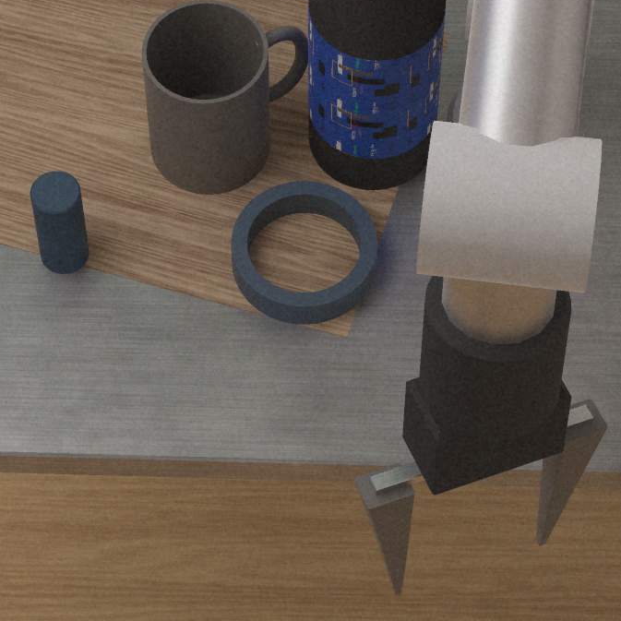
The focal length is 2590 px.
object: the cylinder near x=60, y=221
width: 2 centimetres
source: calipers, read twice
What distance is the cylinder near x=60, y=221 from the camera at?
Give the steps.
Real span ≈ 2.0 cm (your figure)
Edges: (35, 226), (84, 218)
Apparent span = √((84 - 35)² + (226 - 218)²) = 50 px
Depth = focal length · real span / apparent span = 2590 · 2.0 / 50 = 103.6 cm
